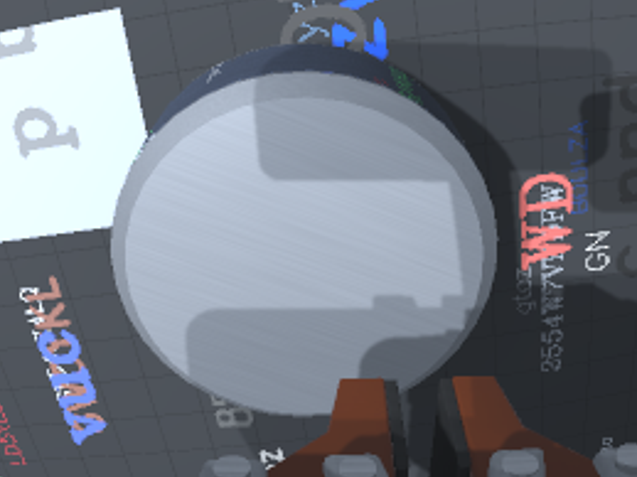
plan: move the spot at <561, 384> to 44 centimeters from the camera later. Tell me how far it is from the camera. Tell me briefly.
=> The depth is 22.7 centimeters.
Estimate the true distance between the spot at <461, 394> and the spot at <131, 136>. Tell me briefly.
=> My estimate is 11.5 centimeters.
